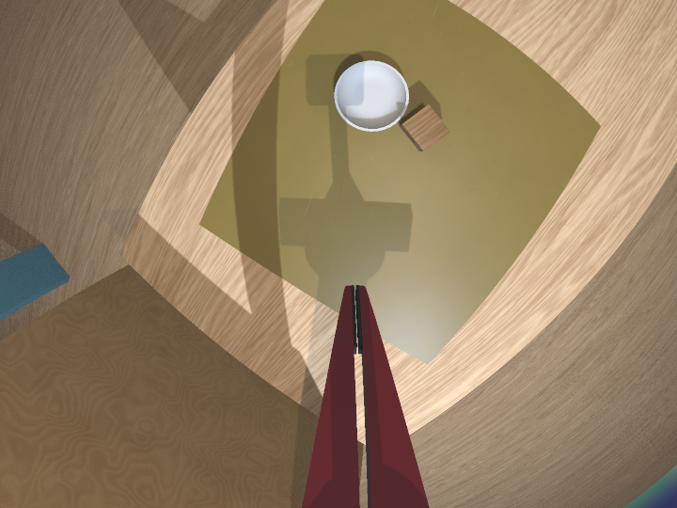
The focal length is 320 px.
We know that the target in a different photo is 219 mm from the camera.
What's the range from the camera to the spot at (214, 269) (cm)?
45.6 centimetres.
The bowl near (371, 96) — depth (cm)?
35.4 centimetres.
